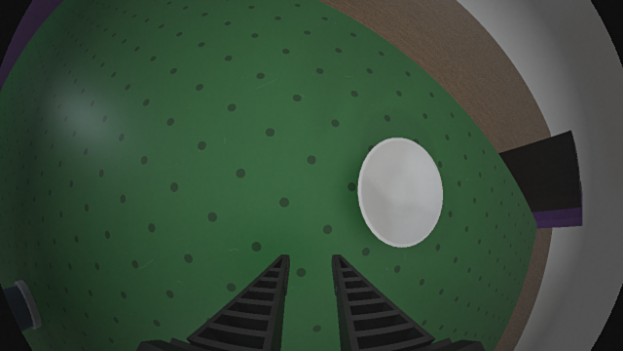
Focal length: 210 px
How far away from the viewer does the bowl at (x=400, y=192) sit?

196 millimetres

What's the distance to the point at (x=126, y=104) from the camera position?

150 millimetres

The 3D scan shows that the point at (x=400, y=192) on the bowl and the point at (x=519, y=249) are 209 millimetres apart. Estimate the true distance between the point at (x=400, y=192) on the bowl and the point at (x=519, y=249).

209 millimetres

